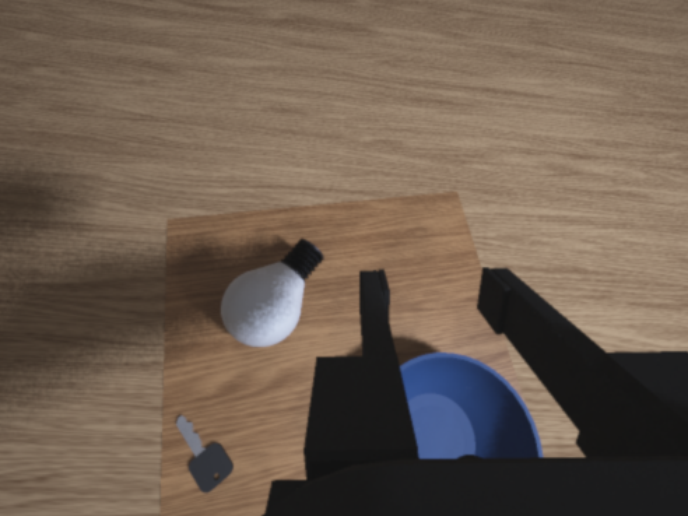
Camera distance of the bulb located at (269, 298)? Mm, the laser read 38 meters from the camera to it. That 38 meters doesn't fit this picture. I'd estimate 0.214 meters.
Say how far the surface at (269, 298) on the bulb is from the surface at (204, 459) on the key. 0.122 meters
